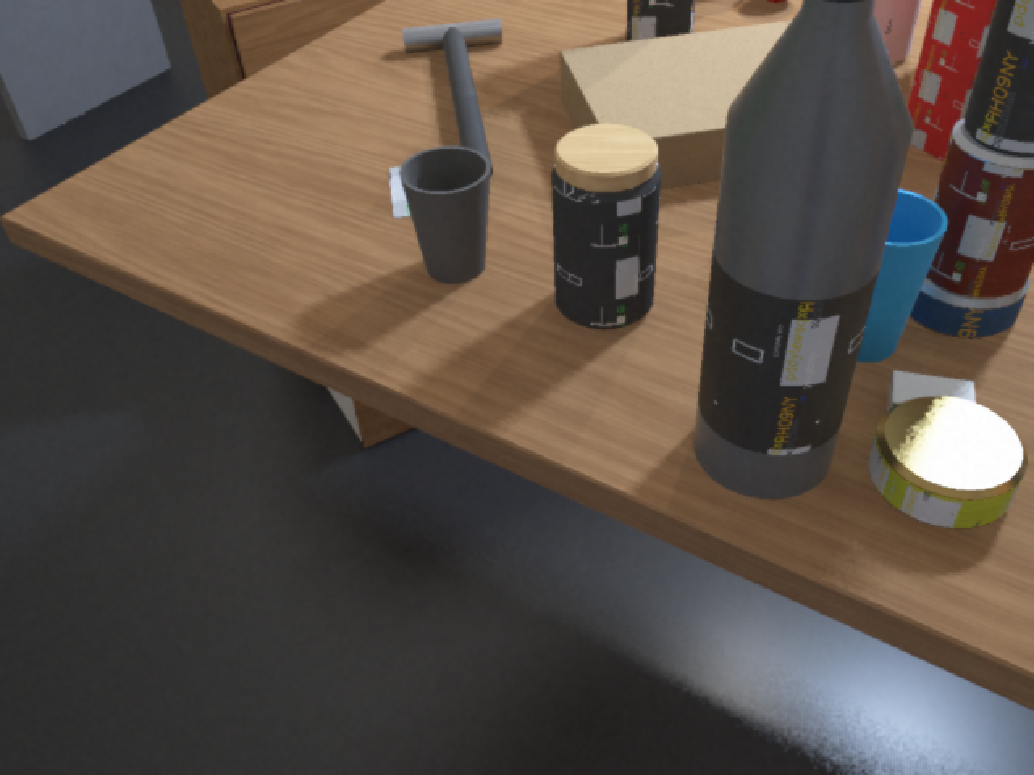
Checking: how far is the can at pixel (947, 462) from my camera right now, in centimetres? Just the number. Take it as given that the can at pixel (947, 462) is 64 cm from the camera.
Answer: 64
